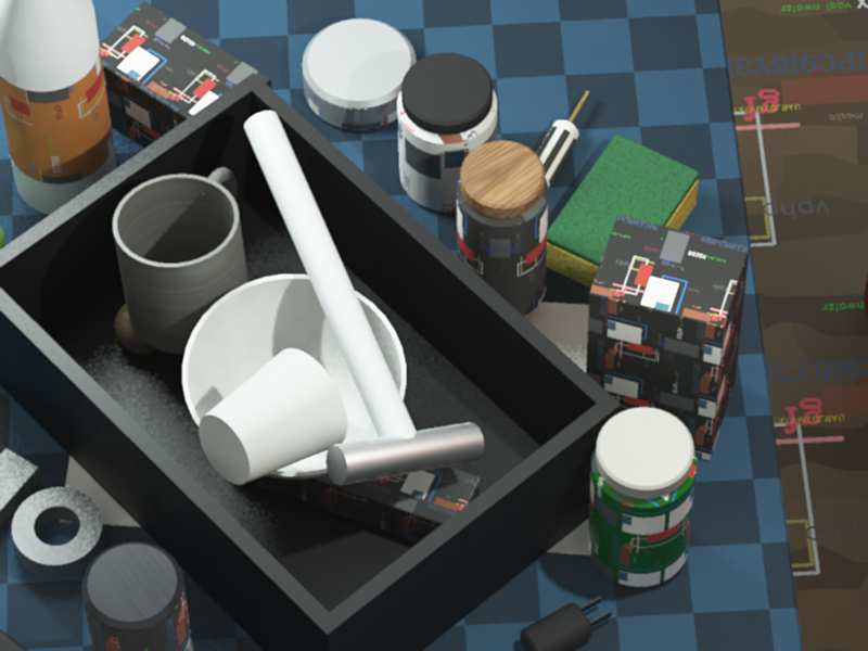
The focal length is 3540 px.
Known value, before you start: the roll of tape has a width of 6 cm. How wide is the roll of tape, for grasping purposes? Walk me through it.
Real size ≈ 6.0 cm, as given
No estimate is needed, so the answer is 6.0 cm.
